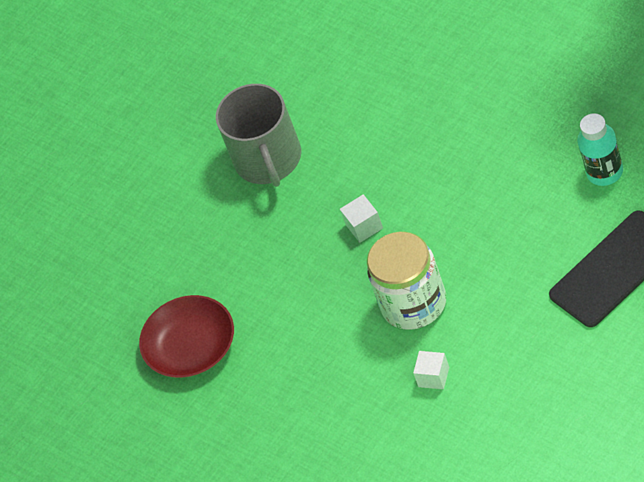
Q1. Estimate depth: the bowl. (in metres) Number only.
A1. 4.12

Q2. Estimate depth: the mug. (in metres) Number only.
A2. 4.27

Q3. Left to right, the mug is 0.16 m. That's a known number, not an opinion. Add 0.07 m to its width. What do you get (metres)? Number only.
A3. 0.23

